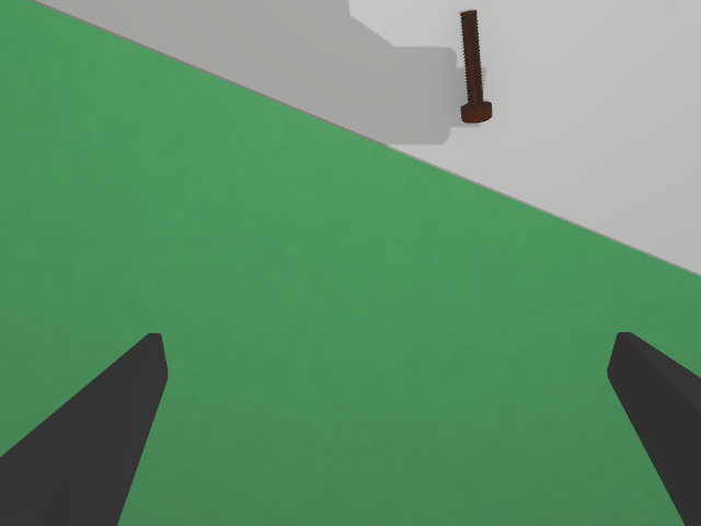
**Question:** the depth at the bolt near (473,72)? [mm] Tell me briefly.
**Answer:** Roughly 331 mm from the viewpoint.

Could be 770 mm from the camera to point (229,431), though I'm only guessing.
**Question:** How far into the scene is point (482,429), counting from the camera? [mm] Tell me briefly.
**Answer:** 1485 mm or so.

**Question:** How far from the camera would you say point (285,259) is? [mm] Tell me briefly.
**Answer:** Roughly 1229 mm.

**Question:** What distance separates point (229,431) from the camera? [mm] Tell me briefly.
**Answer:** Close to 1486 mm.

